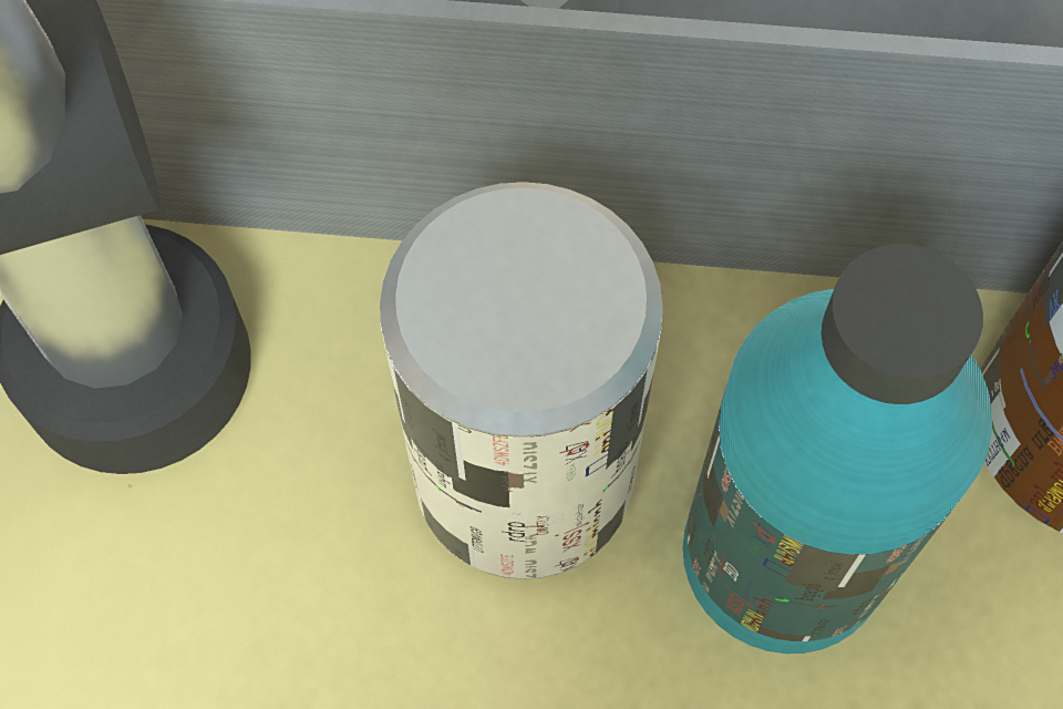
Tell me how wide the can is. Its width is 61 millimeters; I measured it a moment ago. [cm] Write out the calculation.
Actual size ~ 6.1 cm (as stated)
There's nothing to calculate: the width is 6.1 cm.
